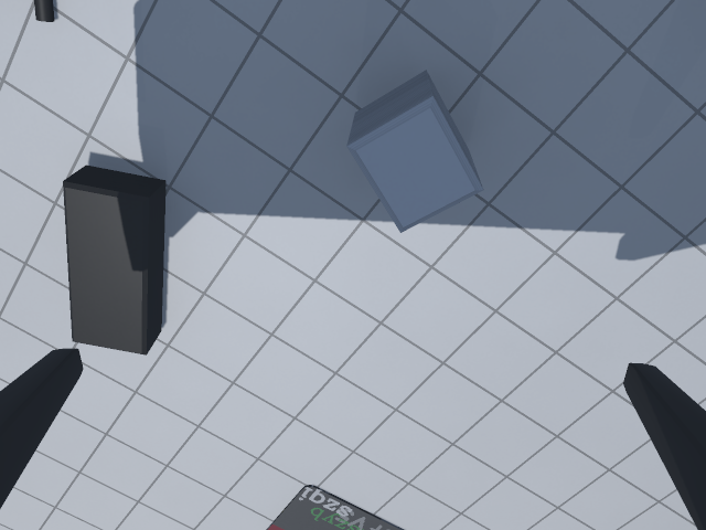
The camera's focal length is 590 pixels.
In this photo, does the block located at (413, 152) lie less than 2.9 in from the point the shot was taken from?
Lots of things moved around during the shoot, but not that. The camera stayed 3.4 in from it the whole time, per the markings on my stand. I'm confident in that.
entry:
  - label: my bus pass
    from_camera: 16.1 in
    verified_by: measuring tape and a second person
No.
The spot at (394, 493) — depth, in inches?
6 in.
